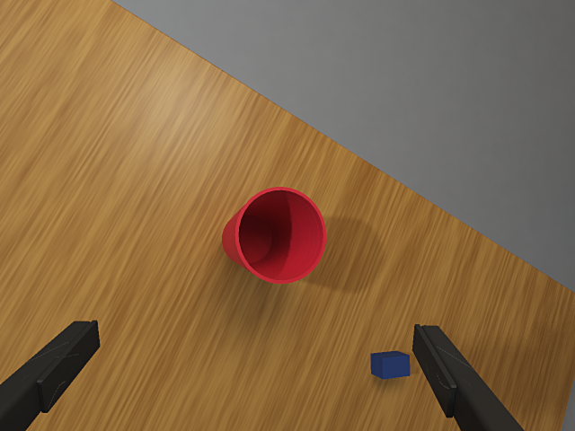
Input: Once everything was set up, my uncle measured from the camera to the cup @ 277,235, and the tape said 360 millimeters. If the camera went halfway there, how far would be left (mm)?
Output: 180 millimeters.
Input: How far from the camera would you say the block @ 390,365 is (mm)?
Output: 382 millimeters.
